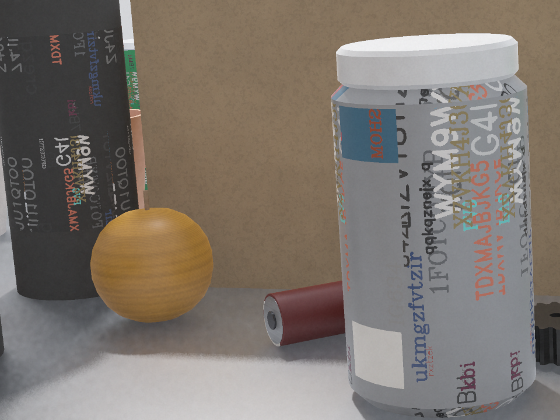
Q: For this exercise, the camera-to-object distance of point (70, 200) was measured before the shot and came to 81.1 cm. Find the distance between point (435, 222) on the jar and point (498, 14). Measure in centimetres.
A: 21.7 cm
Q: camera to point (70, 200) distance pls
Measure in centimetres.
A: 81.1 cm
